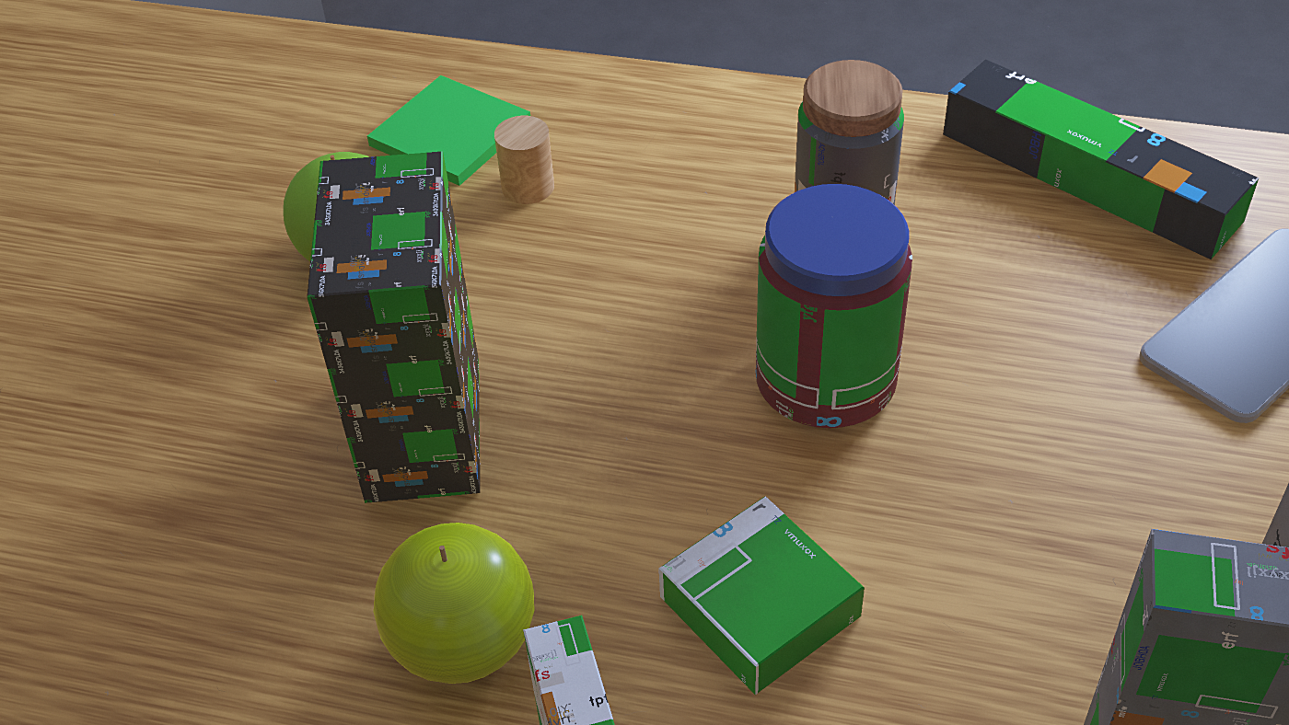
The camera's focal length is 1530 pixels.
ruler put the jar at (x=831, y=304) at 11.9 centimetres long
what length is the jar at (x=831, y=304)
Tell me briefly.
It's 11.9 centimetres.

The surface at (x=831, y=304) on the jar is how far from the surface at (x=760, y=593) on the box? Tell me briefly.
I get 13.4 centimetres.

